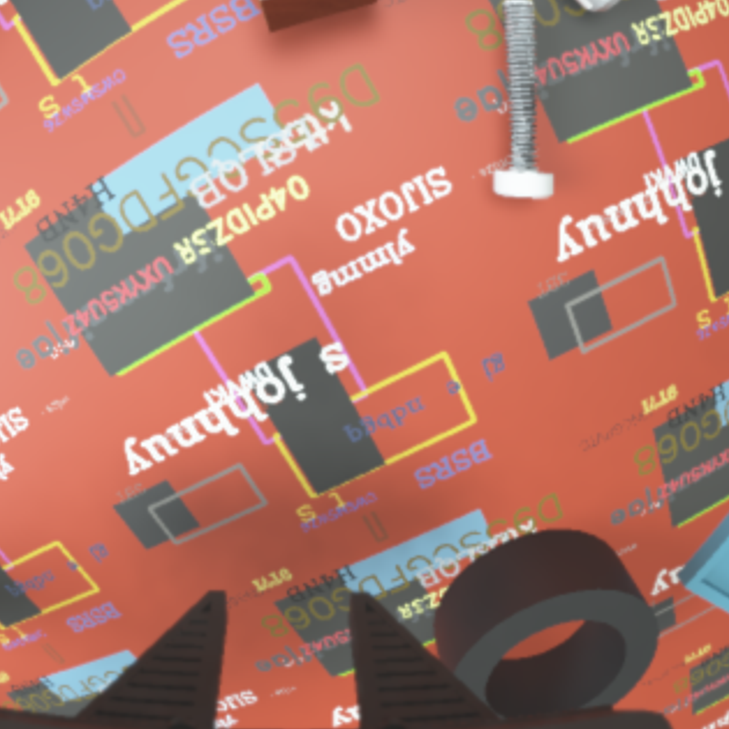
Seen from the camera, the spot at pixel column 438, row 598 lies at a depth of 0.302 meters.
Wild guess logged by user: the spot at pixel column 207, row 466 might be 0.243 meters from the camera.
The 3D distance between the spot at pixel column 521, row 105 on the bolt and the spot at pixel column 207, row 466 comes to 0.199 meters.
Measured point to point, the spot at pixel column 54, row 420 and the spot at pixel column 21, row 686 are 0.206 meters apart.
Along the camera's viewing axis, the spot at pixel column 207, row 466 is 0.264 meters out.
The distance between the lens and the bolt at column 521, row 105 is 0.207 meters.
